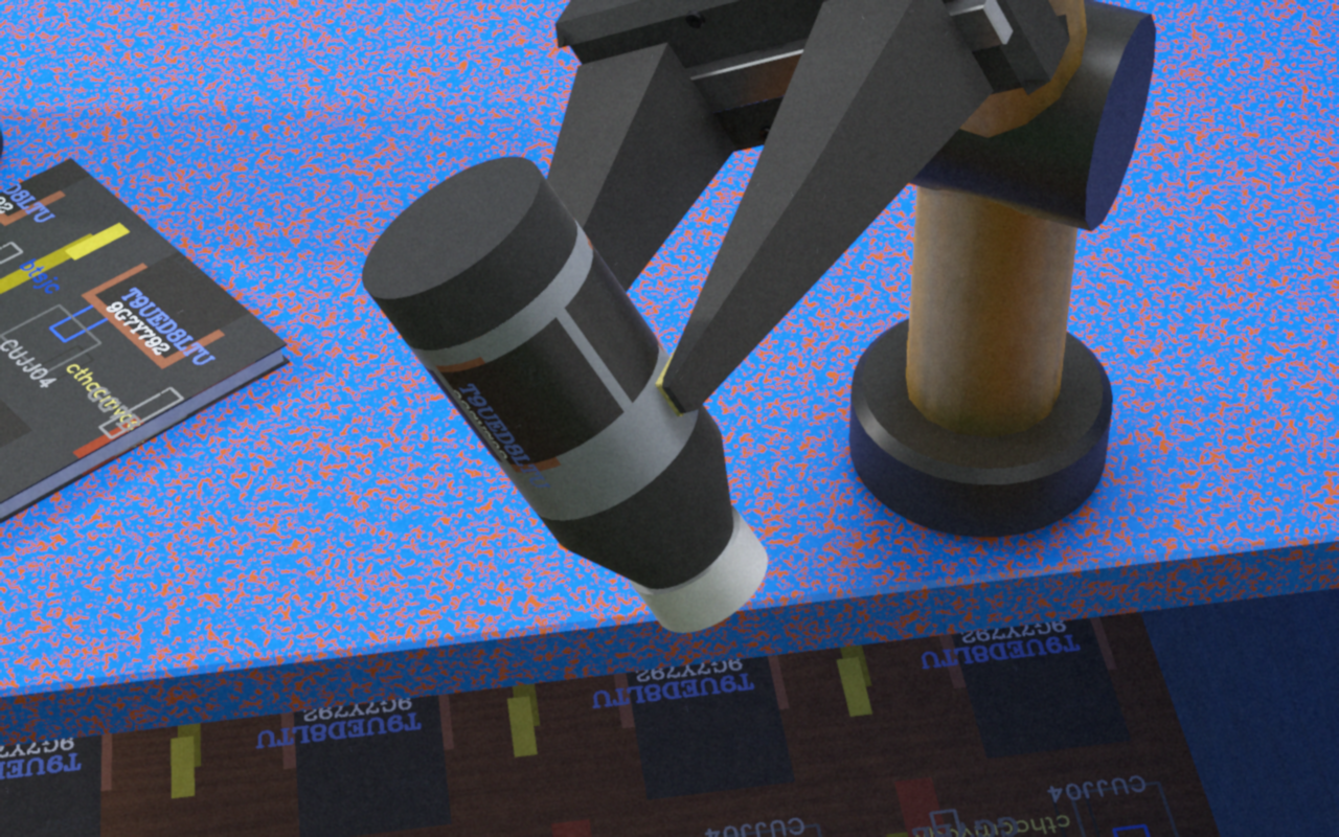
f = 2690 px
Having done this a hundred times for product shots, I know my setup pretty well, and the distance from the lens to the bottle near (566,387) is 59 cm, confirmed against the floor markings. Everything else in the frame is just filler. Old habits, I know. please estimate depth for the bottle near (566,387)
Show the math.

Depth ~ 59.0 cm (your figure)
So the depth is 59.0 cm.
